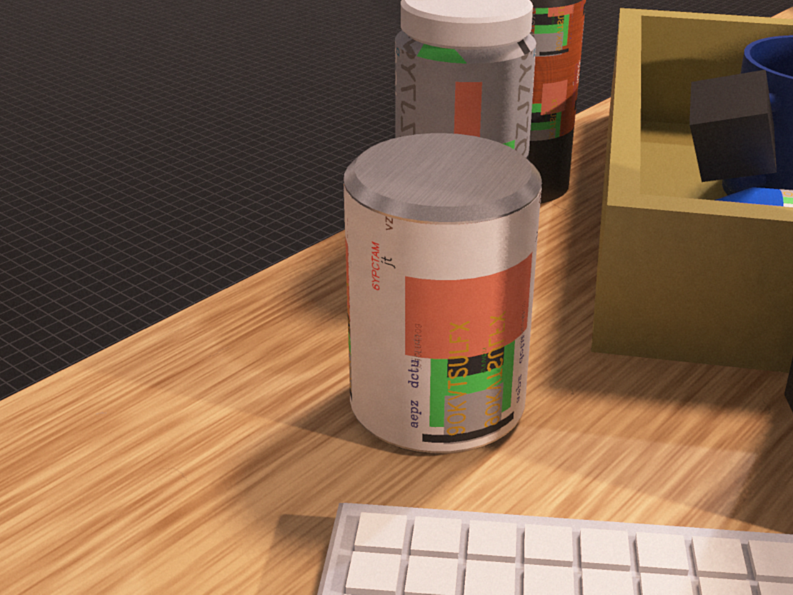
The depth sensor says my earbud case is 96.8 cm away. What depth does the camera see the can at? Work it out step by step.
Actual span: about 7.1 cm
Endpoints: (347, 293), (533, 293)
Span in the image = 533 - 347 = 186 px
Focal length: about 1070 px
Distance = focal length * actual span / span in the image = 1070 * 7.1 / 186 = 40.8 cm
